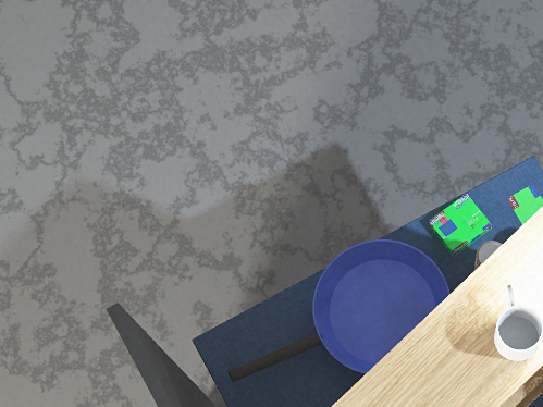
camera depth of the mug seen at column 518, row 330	8.5 ft.
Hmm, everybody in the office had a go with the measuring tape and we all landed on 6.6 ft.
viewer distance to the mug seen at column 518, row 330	6.6 ft.
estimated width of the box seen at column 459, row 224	0.2 ft.
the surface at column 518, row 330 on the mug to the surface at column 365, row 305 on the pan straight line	1.6 ft.
